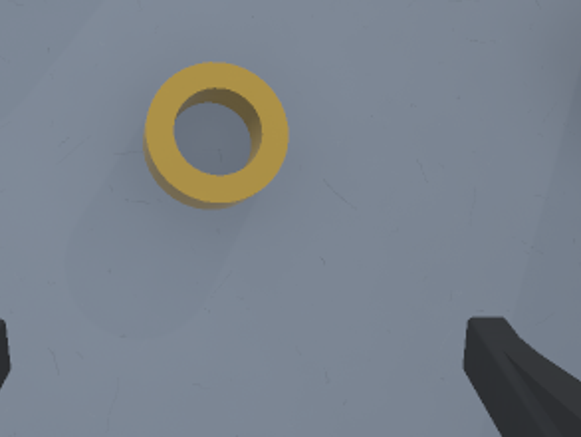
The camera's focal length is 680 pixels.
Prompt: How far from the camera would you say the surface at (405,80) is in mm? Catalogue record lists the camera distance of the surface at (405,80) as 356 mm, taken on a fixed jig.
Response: 356 mm

